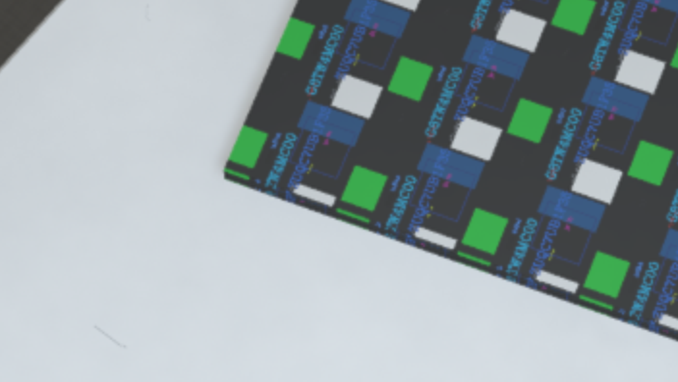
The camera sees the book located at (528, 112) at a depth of 162 centimeters.
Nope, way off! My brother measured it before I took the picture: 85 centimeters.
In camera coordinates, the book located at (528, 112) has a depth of 85 centimeters.
